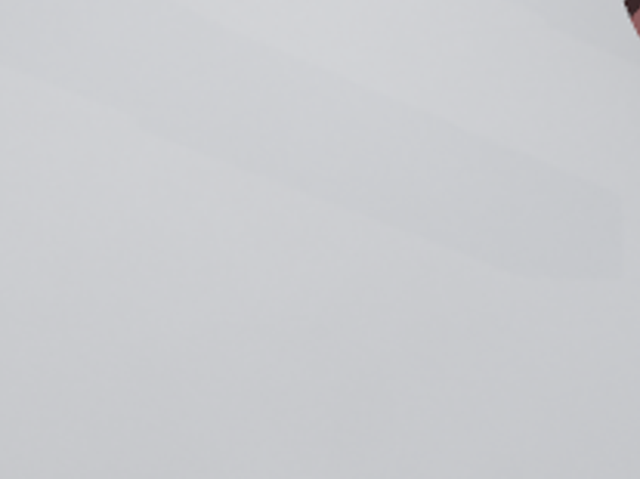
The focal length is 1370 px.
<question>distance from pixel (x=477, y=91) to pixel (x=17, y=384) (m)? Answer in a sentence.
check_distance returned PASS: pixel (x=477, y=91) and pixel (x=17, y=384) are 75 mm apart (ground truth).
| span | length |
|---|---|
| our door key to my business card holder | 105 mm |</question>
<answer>Measured in 3D, the distance from pixel (x=477, y=91) to pixel (x=17, y=384) is 0.075 meters.</answer>
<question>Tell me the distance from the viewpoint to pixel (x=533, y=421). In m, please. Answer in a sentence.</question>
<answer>In camera coordinates, pixel (x=533, y=421) has a depth of 0.187 meters.</answer>
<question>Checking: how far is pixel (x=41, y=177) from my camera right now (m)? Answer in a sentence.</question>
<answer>The depth of pixel (x=41, y=177) is 0.184 meters.</answer>
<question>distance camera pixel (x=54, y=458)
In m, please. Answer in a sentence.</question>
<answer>The camera depth at pixel (x=54, y=458) is 0.199 meters.</answer>
